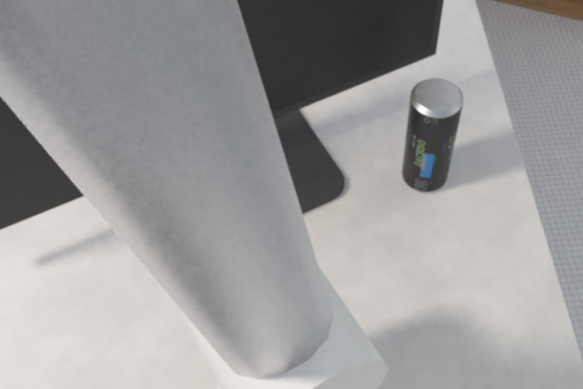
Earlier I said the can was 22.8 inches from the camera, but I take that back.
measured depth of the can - 26 inches
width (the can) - 2 inches
